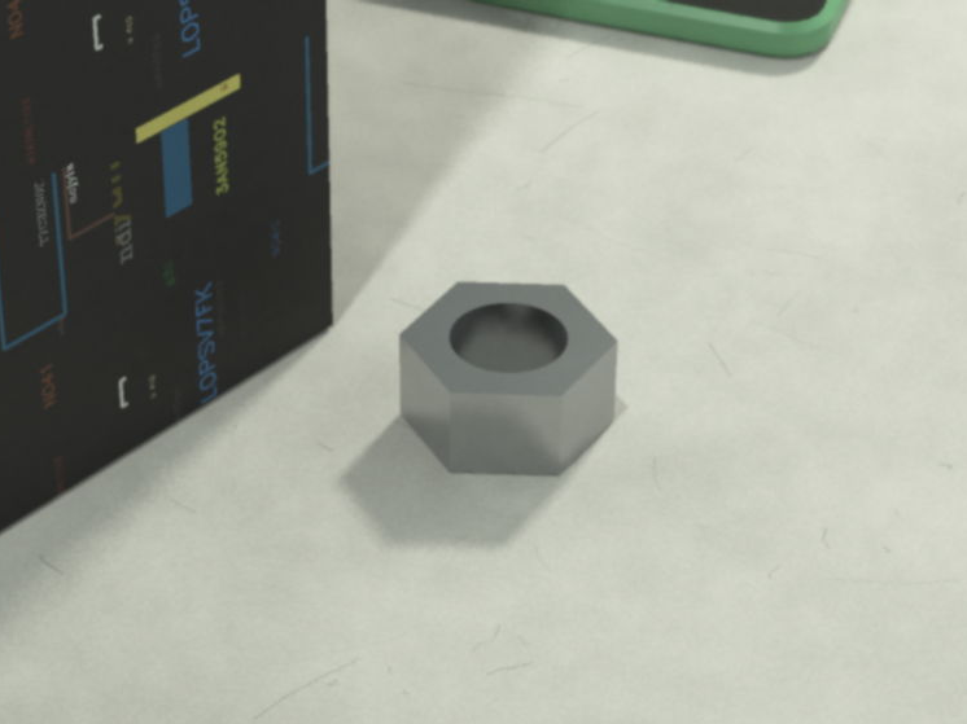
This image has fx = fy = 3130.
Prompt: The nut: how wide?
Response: 1.4 inches

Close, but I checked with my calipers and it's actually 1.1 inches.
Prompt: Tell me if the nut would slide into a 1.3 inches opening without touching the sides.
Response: yes

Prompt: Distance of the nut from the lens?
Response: 15.7 inches

